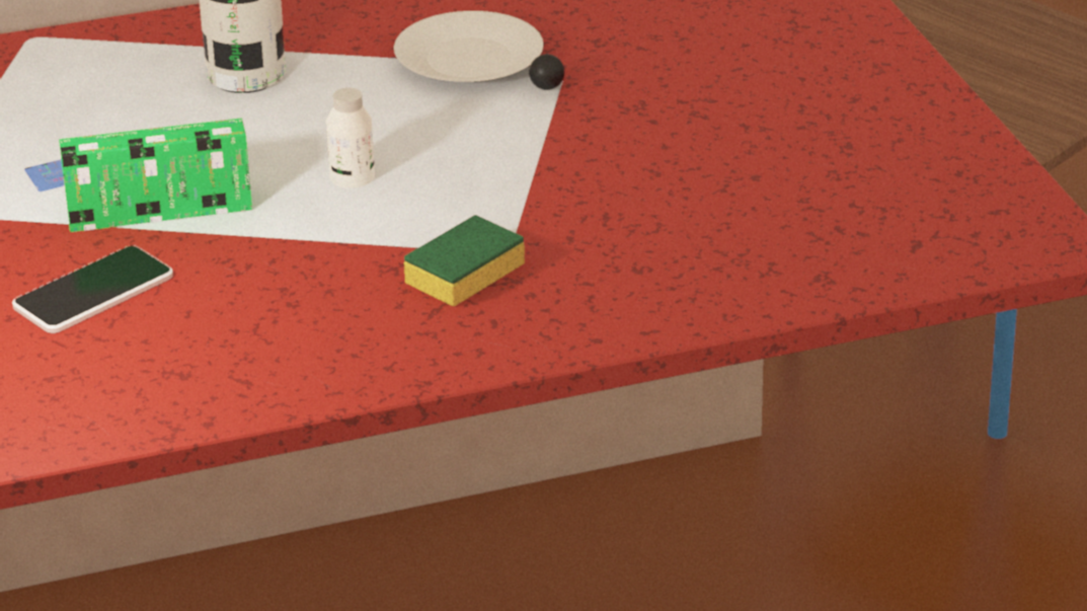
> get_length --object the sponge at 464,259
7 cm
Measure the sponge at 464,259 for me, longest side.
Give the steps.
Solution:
Real size ≈ 7.0 cm (your figure)
So the length is 7.0 cm.
